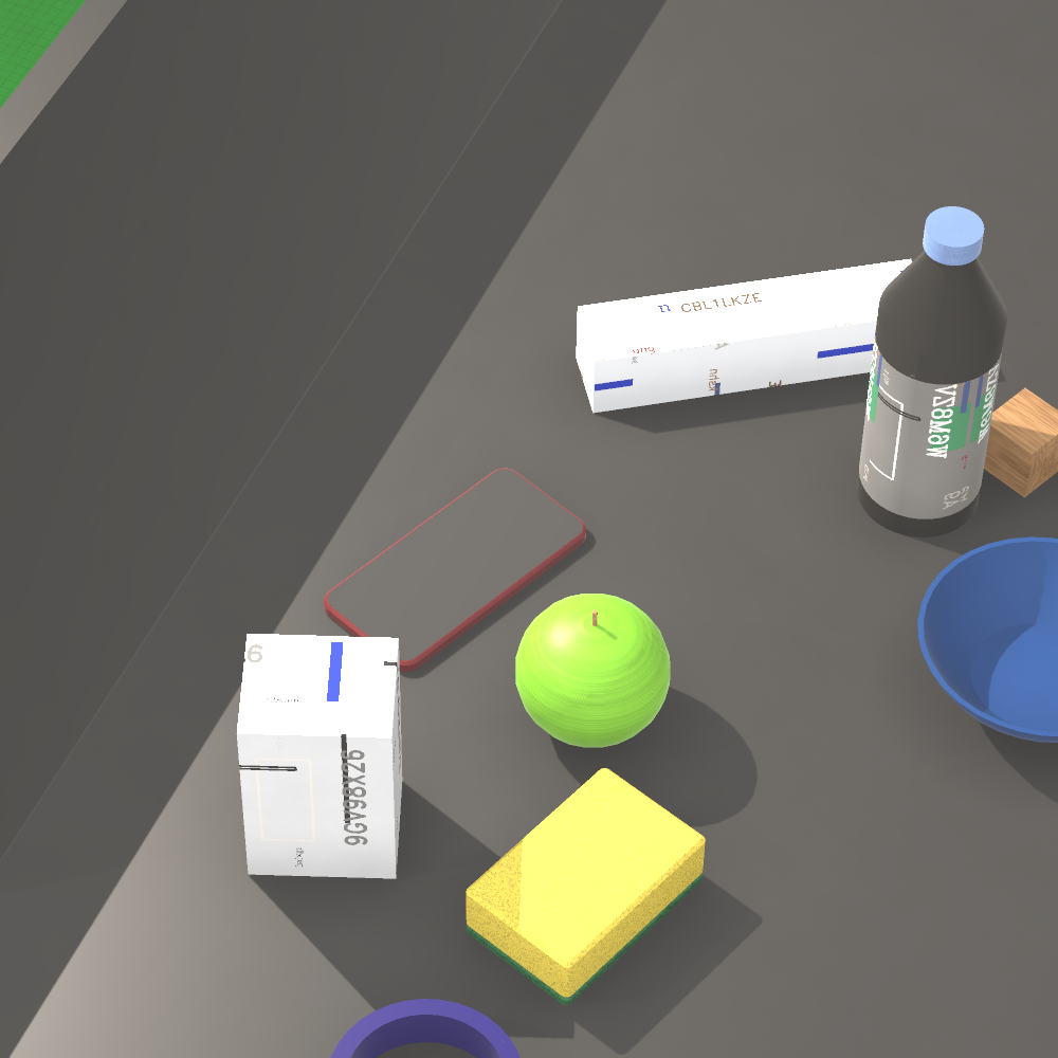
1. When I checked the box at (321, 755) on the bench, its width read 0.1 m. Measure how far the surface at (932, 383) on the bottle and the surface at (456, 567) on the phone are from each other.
Between the surface at (932, 383) on the bottle and the surface at (456, 567) on the phone, the distance is 0.33 m.
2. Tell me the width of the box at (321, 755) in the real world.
Width-wise, the box at (321, 755) comes in at 0.1 m.
